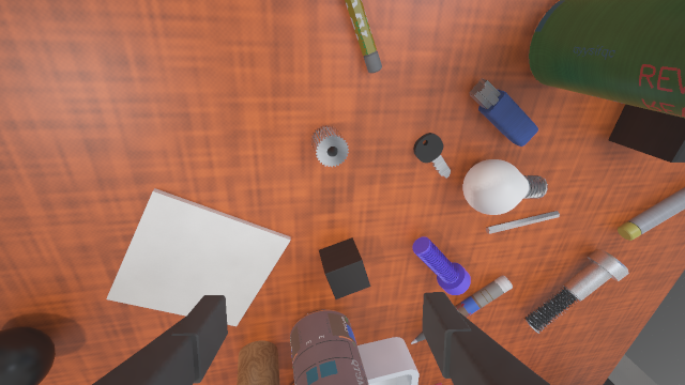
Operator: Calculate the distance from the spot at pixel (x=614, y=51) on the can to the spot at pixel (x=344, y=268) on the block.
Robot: 186 mm.
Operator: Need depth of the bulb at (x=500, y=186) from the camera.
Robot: 205 mm.
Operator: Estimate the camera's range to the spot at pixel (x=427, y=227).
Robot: 255 mm.
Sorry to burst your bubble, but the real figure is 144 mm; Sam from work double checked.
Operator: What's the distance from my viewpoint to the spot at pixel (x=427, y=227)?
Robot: 144 mm.
